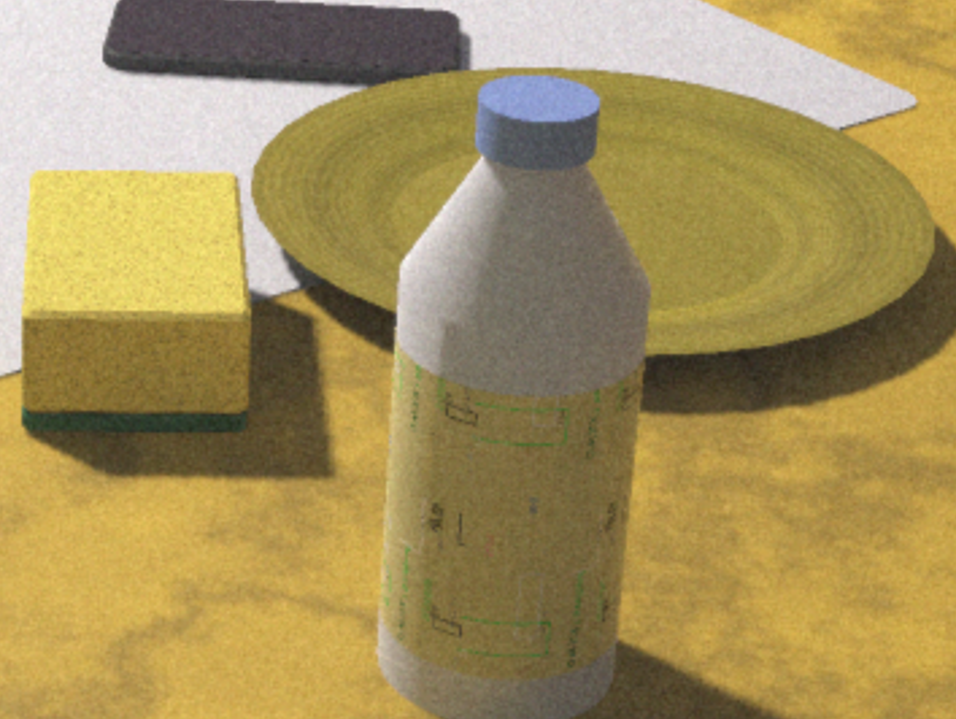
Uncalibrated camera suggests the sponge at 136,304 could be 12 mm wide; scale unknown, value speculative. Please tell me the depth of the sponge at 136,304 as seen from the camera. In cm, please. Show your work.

Real size ≈ 6.9 cm
Opposite edges: (22, 301), (249, 301)
Size in pixels = 249 − 22 = 227 px
Focal length ≈ 2970 px
Distance from the camera = focal length × real size ÷ size in pixels = 2970 × 6.9 ÷ 227 = 90.3 cm
